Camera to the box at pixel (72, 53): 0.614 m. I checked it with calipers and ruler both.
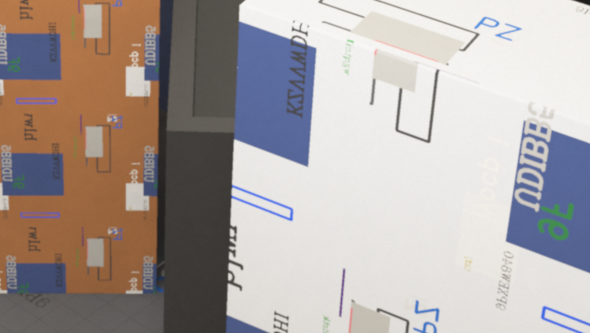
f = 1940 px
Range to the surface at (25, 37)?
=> The camera is 0.609 m from the surface at (25, 37).
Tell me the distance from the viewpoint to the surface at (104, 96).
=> The depth is 0.625 m.
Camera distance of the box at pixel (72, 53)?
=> 0.614 m from the camera.
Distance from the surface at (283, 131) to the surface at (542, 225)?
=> I get 0.074 m.
